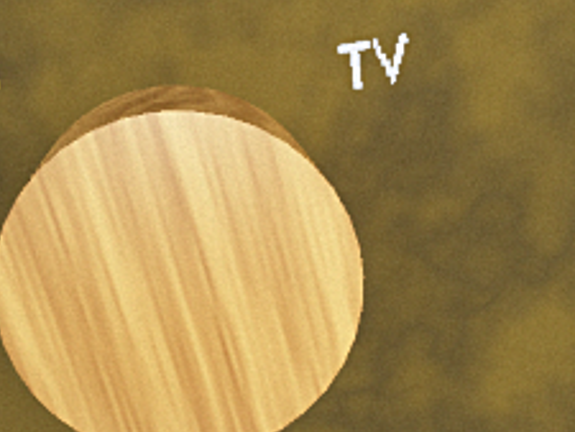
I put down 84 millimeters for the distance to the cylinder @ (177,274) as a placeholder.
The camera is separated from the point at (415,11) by 127 millimeters.
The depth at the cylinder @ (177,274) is 107 millimeters.
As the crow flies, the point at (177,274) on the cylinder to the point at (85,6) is 42 millimeters.
